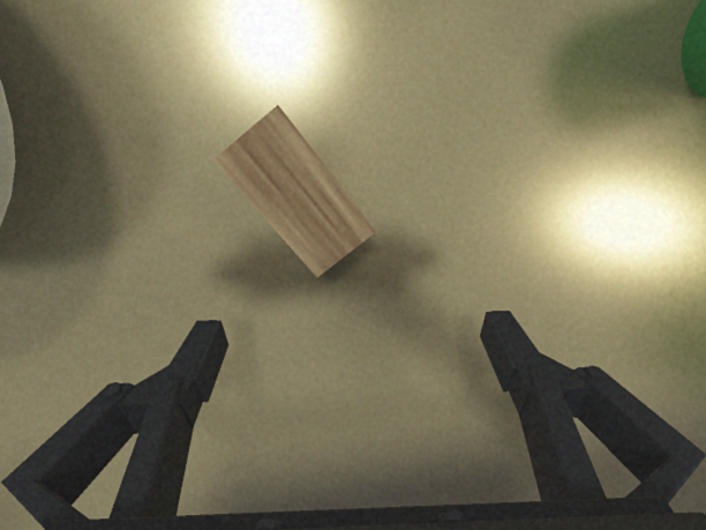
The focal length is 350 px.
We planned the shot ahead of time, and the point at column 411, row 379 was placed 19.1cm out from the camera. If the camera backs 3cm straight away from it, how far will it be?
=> That comes to 22.1cm.
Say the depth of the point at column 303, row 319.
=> The depth is 17.5cm.
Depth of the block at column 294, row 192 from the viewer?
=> It's 12cm away.
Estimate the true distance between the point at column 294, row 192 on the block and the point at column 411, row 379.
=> Straight line: 12.4cm.
